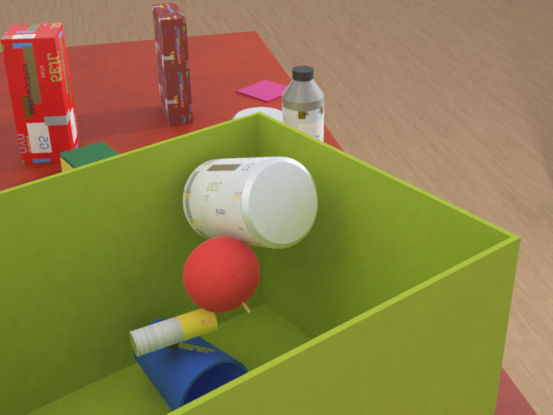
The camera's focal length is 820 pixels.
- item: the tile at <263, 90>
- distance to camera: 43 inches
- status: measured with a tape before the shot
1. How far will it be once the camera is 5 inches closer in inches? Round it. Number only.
38
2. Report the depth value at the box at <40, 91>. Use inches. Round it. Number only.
34
